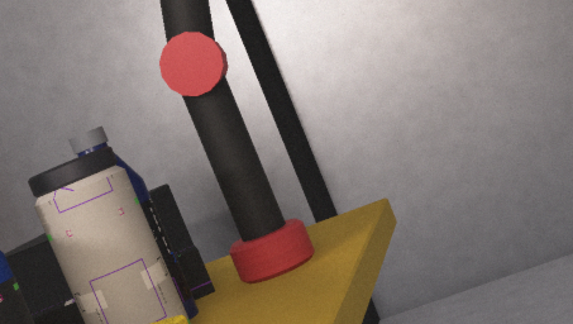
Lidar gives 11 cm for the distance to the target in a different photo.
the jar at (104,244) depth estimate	63.4 cm
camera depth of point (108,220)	63.6 cm
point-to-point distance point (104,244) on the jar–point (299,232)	21.1 cm
